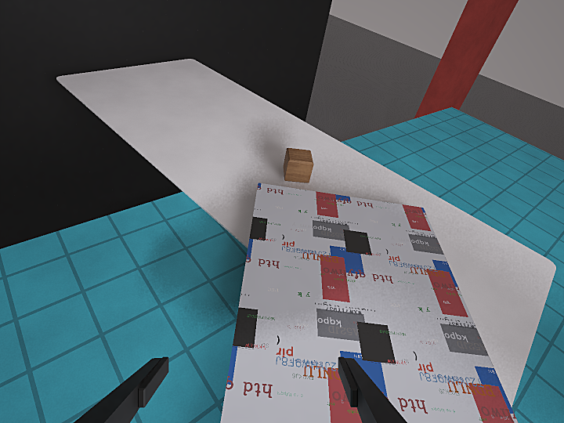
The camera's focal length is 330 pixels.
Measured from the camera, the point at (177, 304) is 20.9cm away.
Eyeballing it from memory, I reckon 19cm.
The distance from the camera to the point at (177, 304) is 20.9cm.
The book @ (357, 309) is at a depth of 21.1cm.
